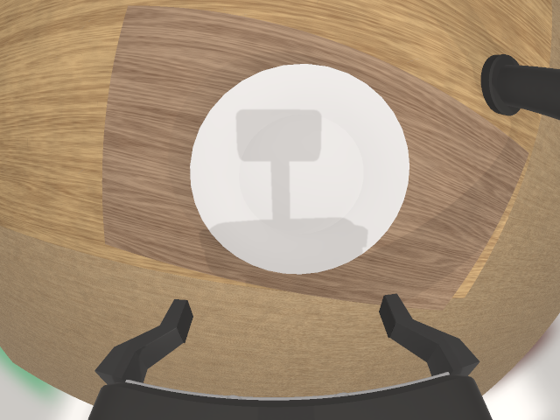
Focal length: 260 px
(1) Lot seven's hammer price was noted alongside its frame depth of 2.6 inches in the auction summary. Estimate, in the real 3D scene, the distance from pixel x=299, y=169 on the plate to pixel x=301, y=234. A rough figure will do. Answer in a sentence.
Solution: In the real scene, pixel x=299, y=169 on the plate and pixel x=301, y=234 are separated by 4 inches, point to point.
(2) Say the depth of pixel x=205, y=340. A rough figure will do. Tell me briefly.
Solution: The depth of pixel x=205, y=340 is 66 inches.
